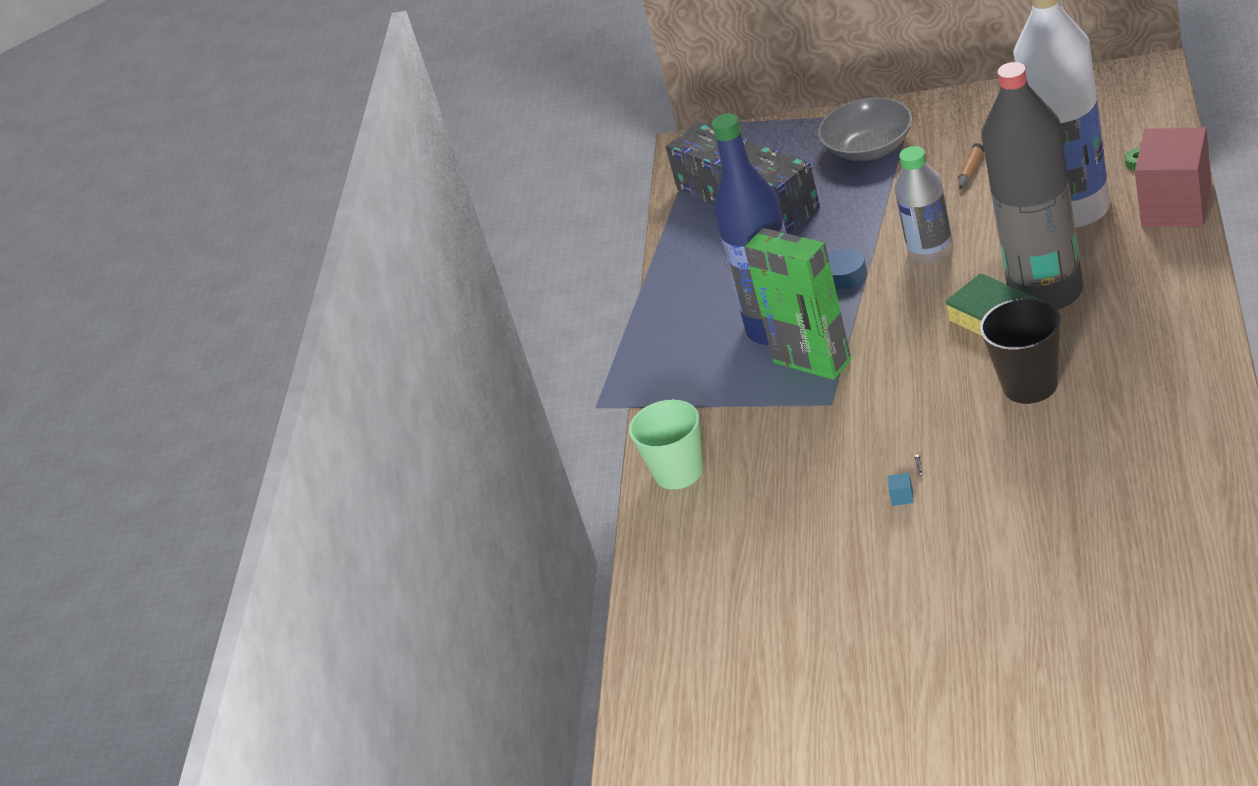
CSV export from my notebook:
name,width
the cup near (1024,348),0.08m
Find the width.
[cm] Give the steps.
Actual span = 8.0 cm (from the question)
No estimate is needed, so the answer is 8.0 cm.
